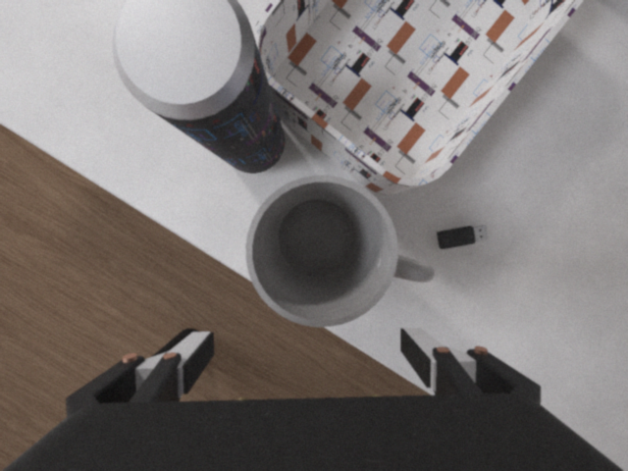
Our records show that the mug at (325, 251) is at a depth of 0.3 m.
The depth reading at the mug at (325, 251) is 0.3 m.
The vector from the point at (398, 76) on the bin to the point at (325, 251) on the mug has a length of 0.2 m.
